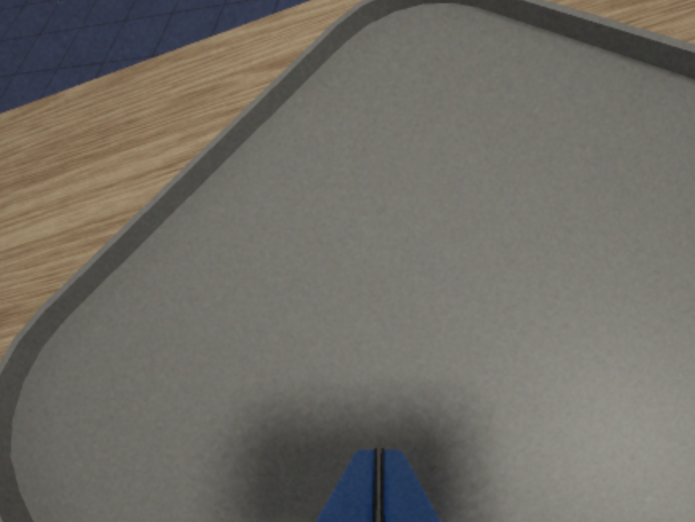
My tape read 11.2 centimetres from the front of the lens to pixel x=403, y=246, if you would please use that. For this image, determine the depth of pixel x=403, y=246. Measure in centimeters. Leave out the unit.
11.2
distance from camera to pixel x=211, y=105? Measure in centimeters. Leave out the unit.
16.5
